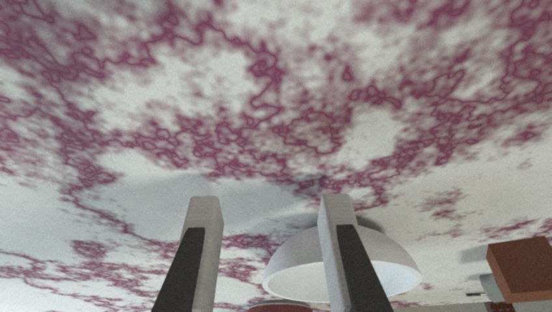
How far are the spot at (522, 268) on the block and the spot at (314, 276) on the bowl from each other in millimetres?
121 mm.
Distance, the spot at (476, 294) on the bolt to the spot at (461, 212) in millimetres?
186 mm.
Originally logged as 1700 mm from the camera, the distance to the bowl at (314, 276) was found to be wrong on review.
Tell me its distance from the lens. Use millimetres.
190 mm.
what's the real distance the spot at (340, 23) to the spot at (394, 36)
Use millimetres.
15 mm.
